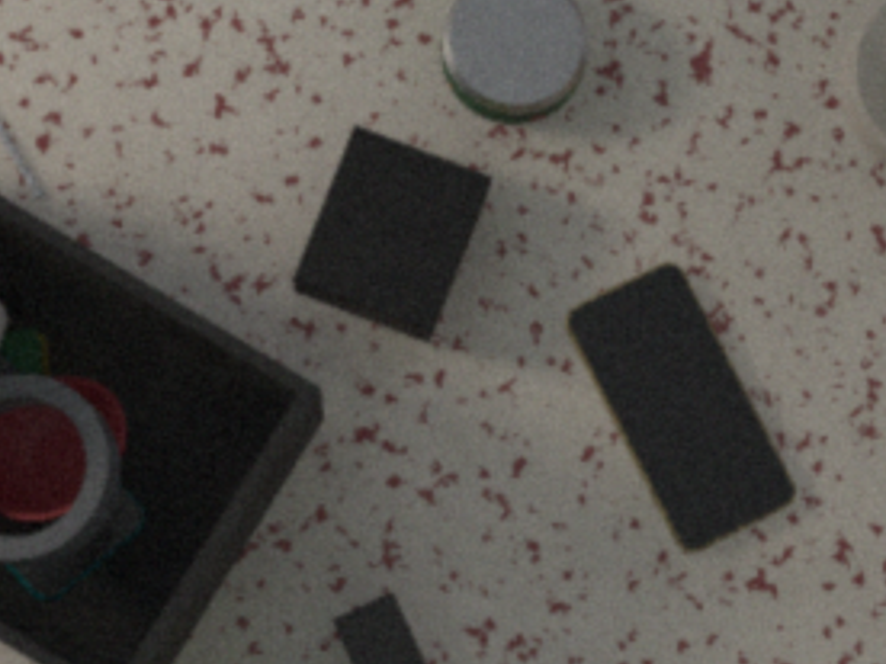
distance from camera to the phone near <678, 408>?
1.46 m
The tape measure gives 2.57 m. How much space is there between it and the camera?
2.57 m
